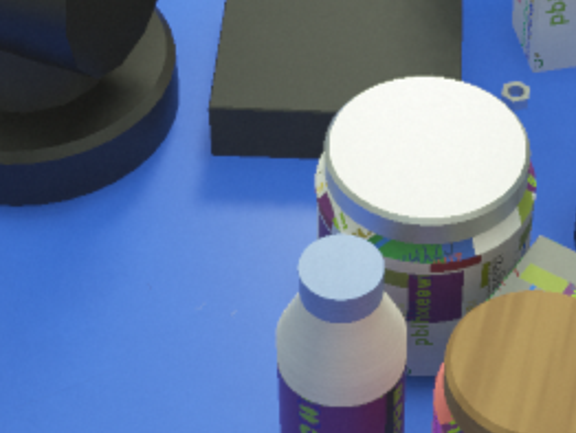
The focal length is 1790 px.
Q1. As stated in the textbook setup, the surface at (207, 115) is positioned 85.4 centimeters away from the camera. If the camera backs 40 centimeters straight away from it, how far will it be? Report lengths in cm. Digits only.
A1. 125.4

